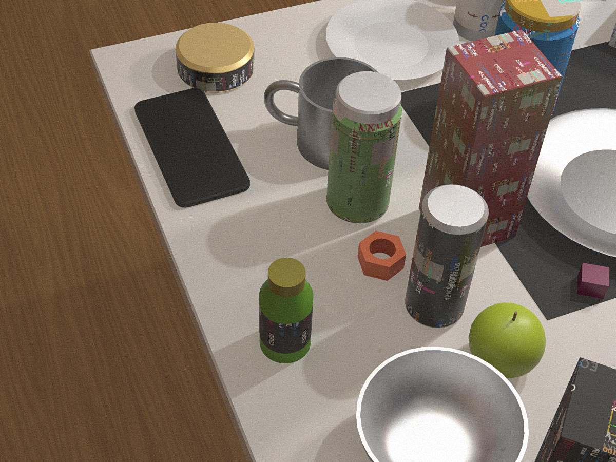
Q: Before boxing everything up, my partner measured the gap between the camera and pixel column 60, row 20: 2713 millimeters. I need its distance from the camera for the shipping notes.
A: 2713 millimeters
